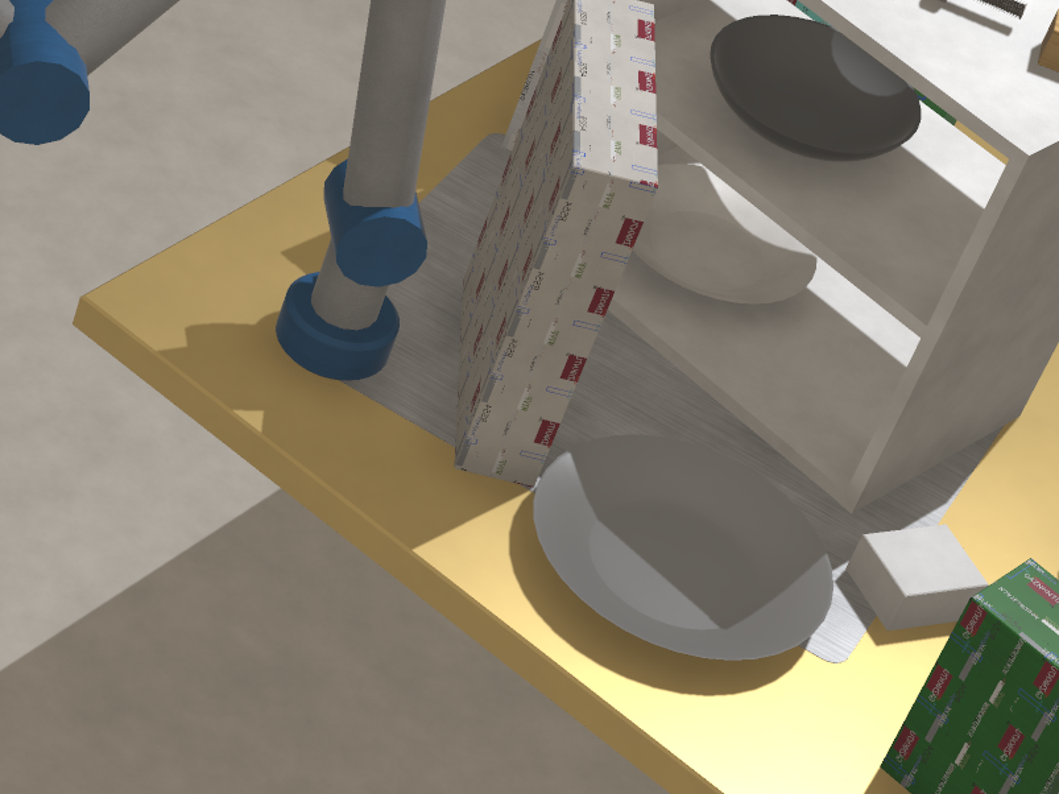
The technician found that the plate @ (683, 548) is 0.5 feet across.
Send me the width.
0.5 feet

